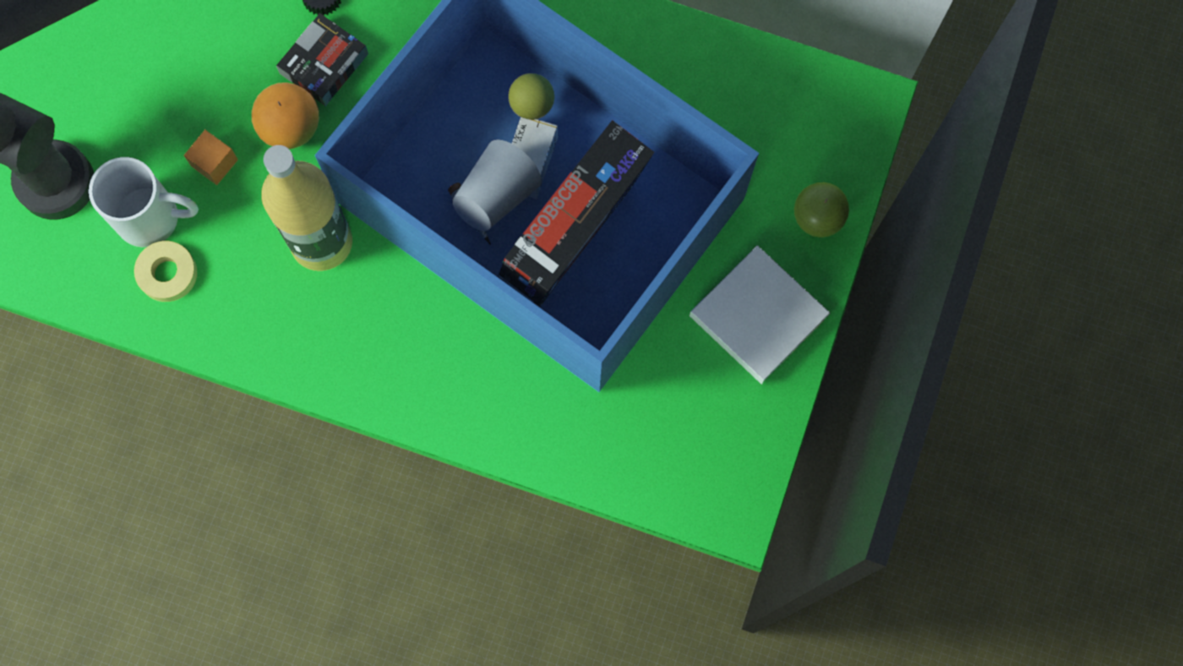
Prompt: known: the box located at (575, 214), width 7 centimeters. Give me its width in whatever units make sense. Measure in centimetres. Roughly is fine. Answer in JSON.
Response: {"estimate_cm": 7}

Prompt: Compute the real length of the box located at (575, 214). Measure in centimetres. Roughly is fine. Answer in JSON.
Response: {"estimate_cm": 24}

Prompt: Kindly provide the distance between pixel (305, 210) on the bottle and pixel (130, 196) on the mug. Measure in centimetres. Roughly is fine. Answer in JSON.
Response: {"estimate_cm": 36}

